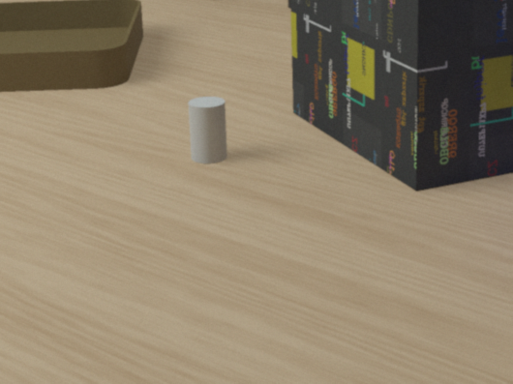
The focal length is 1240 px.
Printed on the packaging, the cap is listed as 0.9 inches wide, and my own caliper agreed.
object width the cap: 0.9 inches
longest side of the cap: 1.7 inches
